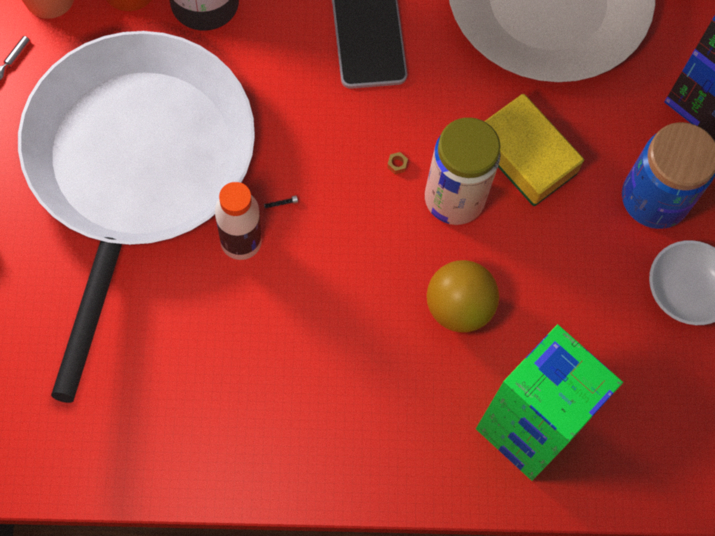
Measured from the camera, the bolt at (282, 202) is 1310 mm away.
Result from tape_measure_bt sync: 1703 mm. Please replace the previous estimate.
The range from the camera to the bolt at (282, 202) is 1703 mm.
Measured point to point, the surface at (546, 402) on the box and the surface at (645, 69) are 637 mm apart.
